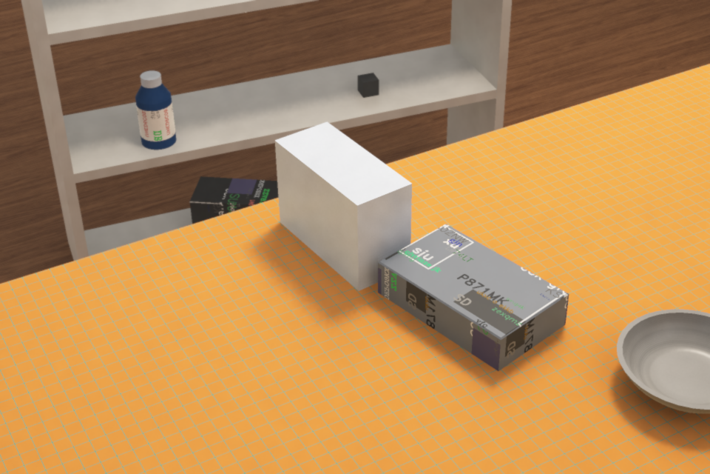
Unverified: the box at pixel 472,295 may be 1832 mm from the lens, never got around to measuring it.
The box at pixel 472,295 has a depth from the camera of 638 mm.
